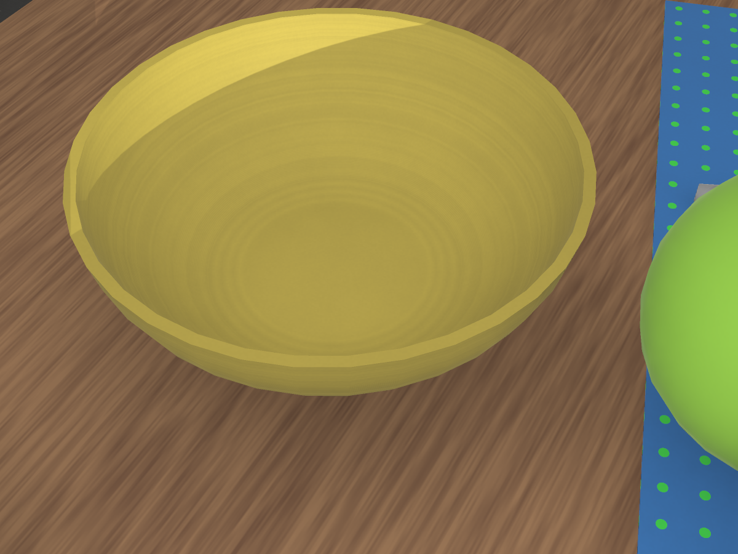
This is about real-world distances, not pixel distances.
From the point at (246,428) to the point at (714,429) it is 0.11 m.
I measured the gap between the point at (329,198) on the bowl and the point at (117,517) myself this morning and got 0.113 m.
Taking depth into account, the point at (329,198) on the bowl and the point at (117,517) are 0.113 m apart.
